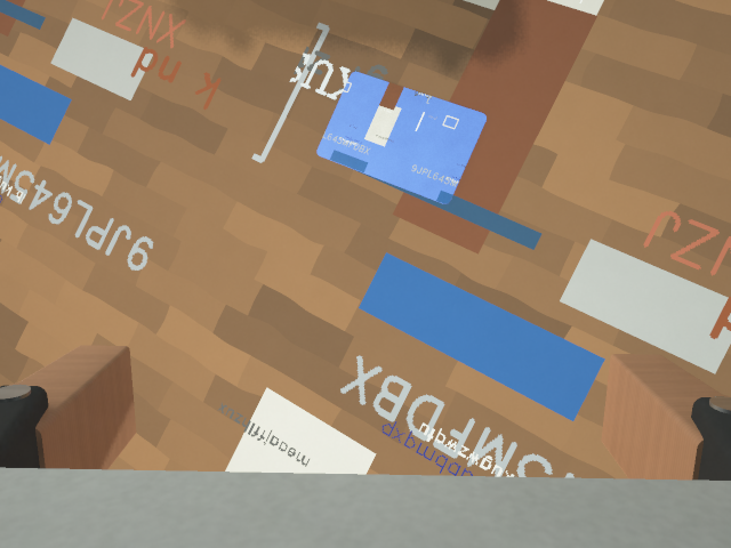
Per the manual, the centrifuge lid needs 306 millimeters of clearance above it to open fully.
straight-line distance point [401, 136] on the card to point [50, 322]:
257 millimeters
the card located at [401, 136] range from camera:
355 millimeters
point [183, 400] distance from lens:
375 millimeters
